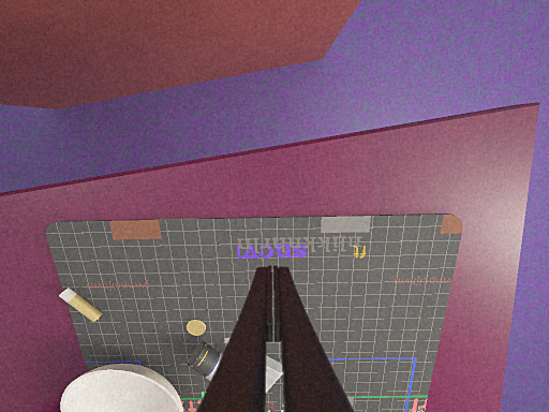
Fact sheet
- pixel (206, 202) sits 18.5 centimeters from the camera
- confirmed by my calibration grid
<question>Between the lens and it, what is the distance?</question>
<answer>18.5 centimeters.</answer>
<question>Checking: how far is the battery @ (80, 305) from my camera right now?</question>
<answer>20.2 centimeters.</answer>
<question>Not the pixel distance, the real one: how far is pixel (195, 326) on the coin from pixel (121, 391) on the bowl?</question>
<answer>10.4 centimeters.</answer>
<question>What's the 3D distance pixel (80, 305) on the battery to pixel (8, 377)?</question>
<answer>12.9 centimeters.</answer>
